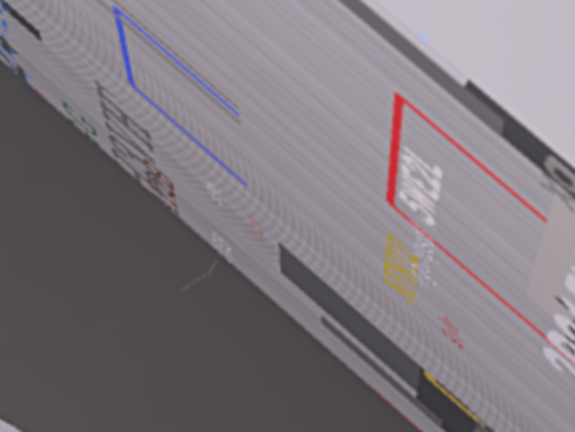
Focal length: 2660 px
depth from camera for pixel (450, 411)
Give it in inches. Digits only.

18

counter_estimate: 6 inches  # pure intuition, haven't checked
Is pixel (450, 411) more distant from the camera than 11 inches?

Yes

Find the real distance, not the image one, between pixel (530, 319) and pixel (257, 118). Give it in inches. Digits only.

2

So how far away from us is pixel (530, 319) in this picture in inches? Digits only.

14

